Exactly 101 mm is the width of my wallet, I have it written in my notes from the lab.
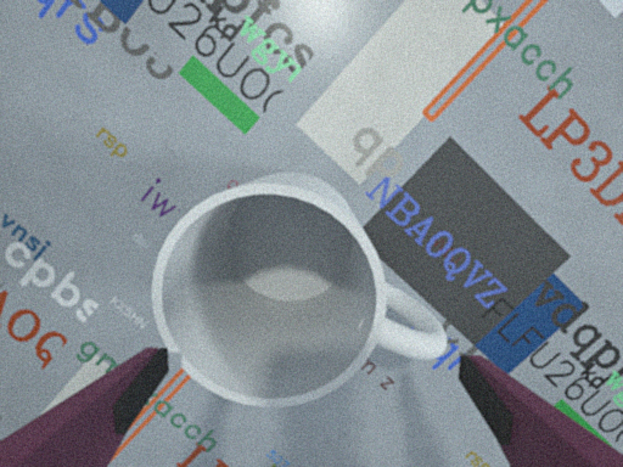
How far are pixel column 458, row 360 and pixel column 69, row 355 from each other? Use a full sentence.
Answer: A straight line from pixel column 458, row 360 to pixel column 69, row 355 would be 218 mm long.
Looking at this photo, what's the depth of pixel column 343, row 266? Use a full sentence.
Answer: Relative to the camera, pixel column 343, row 266 sits at a depth of 210 mm.
